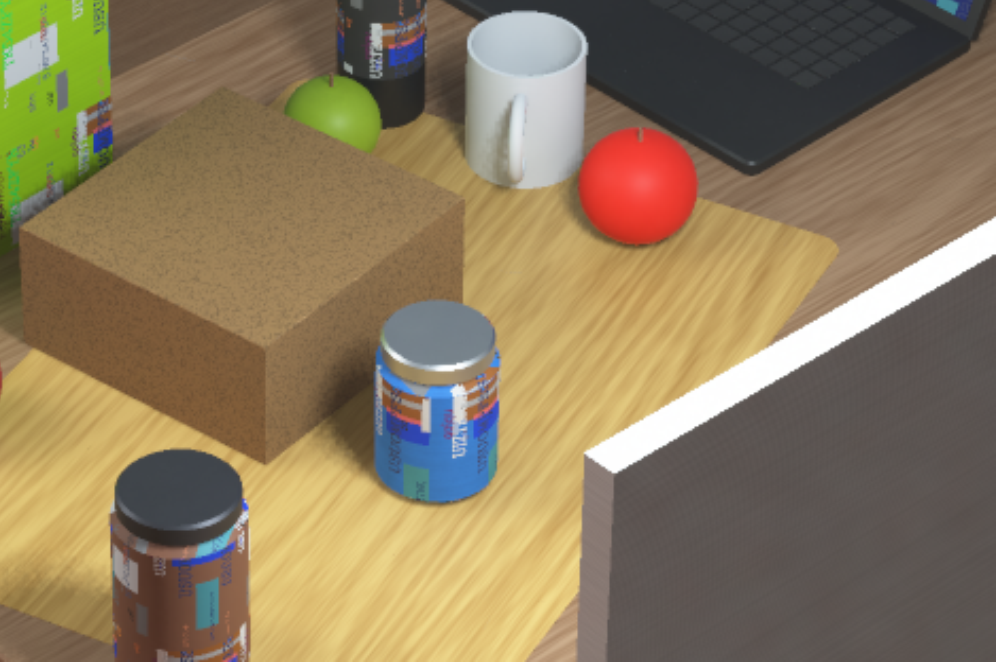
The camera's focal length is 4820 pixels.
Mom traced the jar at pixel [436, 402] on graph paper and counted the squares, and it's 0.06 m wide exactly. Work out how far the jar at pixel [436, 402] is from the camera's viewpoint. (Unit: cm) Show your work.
True size ≈ 6.0 cm (given)
Endpoints: (377, 399), (498, 402)
Size in pixels = √((498 − 377)² + (402 − 399)²) = 121 px
Distance = focal length × true size / size in pixels = 4820 × 6.0 / 121 = 239.0 cm
